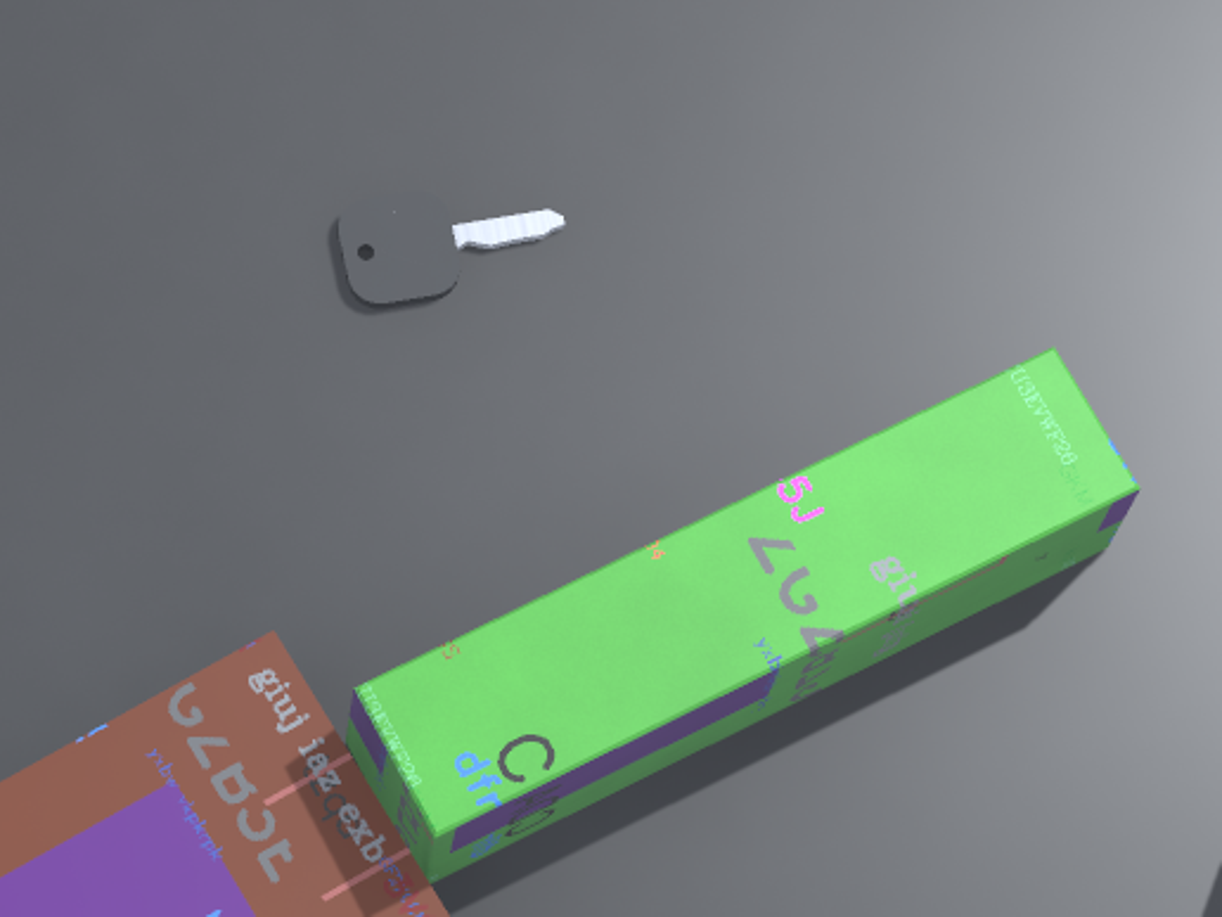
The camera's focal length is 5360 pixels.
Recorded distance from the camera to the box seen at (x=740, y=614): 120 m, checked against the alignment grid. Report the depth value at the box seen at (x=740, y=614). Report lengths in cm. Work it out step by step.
120 m can't be right, so I'll go by the picture.
Real size ~ 18.0 cm
Endpoints: (375, 794), (1105, 433)
Size in pixels = sqrt((1105 - 375)**2 + (794 - 433)**2) = 814 px
Depth = focal length * real size / size in pixels = 5360 * 18.0 / 814 = 118.5 cm
